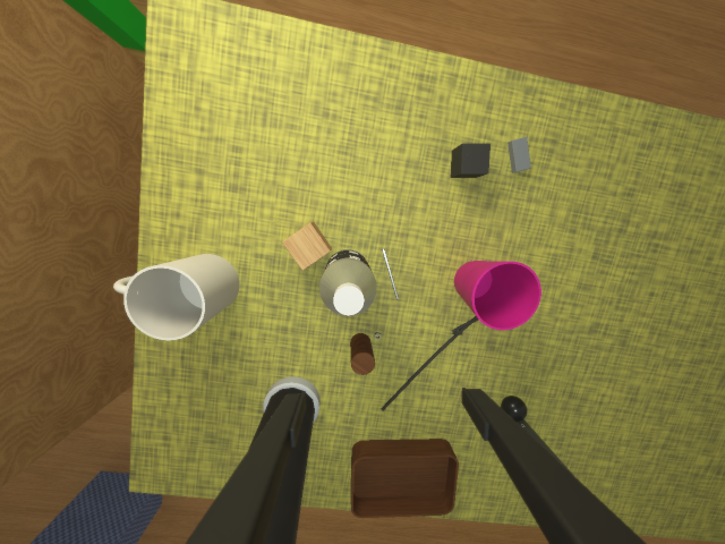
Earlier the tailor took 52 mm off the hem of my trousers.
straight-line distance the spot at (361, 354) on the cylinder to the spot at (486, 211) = 286 mm
